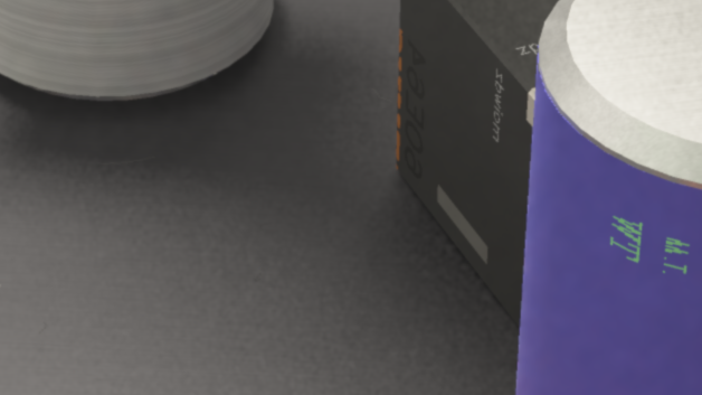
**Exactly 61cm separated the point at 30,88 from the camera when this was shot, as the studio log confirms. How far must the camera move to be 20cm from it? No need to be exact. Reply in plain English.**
That comes to 41cm.

